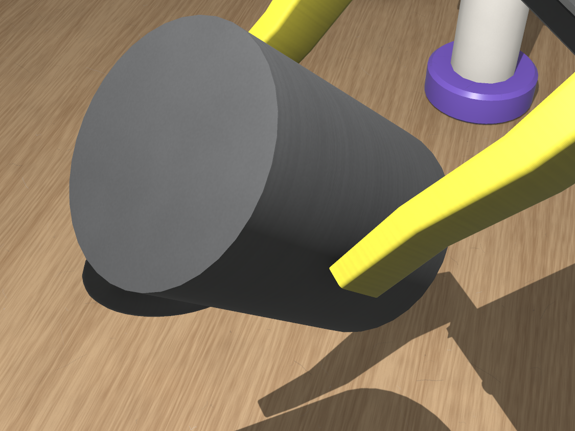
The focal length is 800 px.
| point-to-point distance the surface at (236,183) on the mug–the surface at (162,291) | 34 millimeters |
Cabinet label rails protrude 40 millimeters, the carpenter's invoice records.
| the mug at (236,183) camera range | 192 millimeters |
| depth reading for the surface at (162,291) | 199 millimeters |
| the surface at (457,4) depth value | 940 millimeters |
